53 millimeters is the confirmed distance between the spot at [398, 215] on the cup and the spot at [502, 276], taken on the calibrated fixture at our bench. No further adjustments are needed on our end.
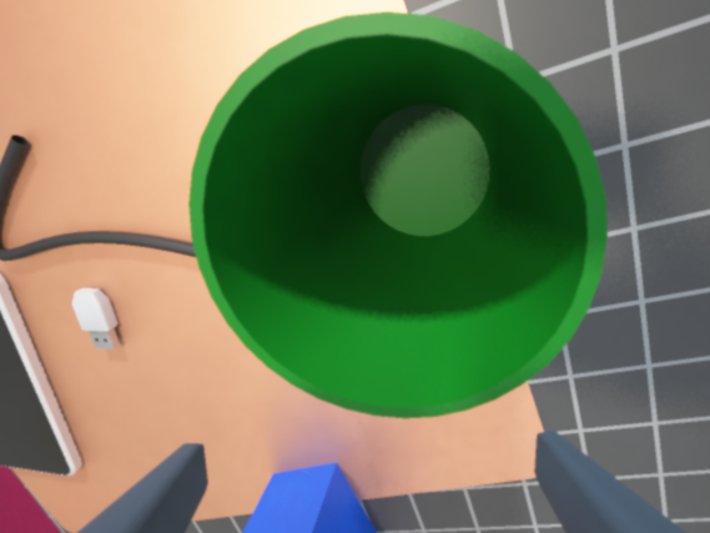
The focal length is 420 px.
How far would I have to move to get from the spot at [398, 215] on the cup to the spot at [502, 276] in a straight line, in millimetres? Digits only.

53

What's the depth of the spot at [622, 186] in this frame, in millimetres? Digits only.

119

